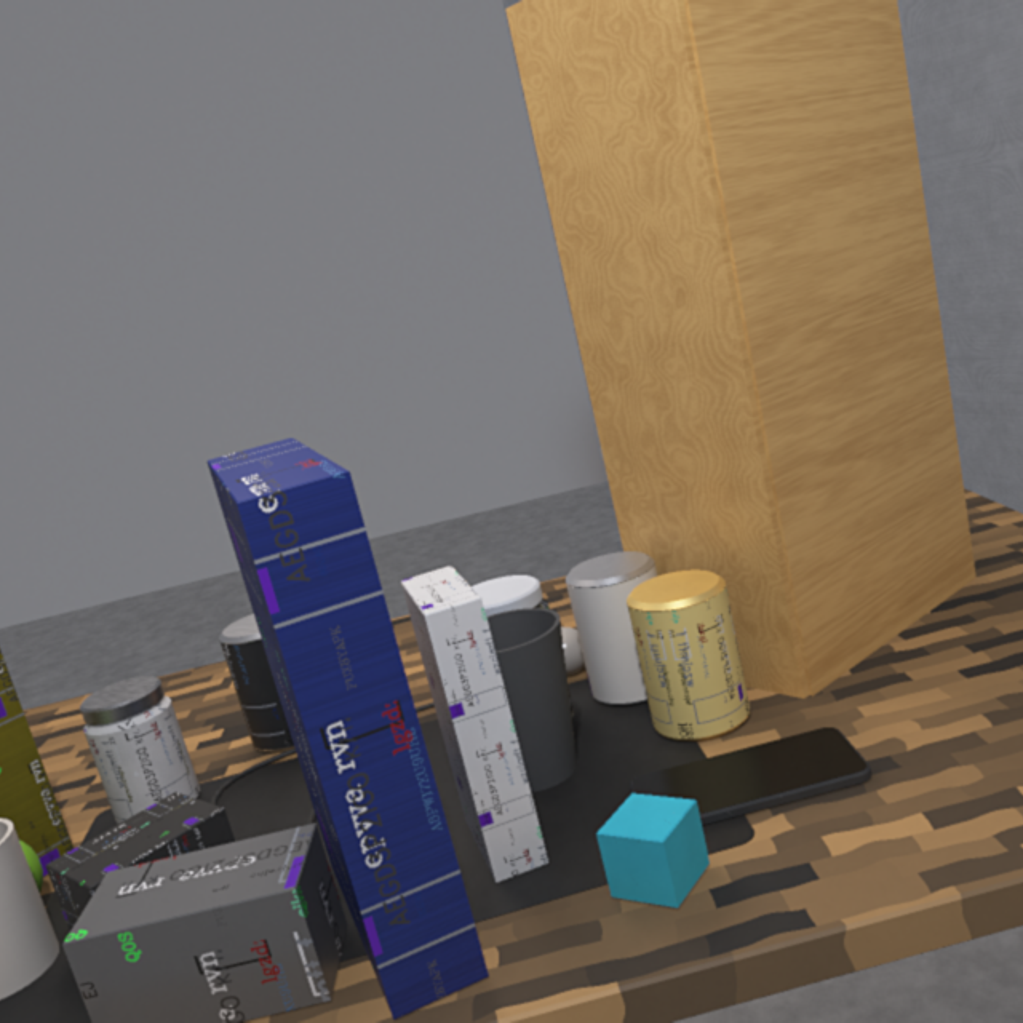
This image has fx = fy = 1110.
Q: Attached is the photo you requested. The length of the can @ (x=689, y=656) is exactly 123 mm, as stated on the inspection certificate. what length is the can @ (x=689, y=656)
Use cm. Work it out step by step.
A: True size = 12.3 cm (as stated)
There's nothing to calculate: the length is 12.3 cm.
